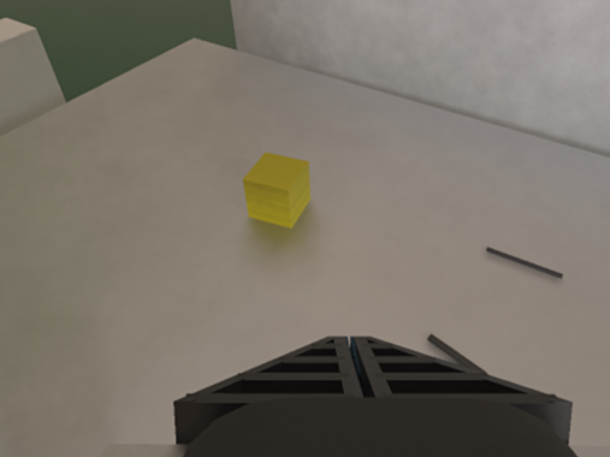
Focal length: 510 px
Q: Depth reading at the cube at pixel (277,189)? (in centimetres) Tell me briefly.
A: About 44 cm from the camera.
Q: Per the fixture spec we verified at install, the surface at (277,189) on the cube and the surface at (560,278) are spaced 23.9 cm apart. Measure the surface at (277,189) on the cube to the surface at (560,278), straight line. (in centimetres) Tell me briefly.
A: No need to estimate: it's 23.9 cm.
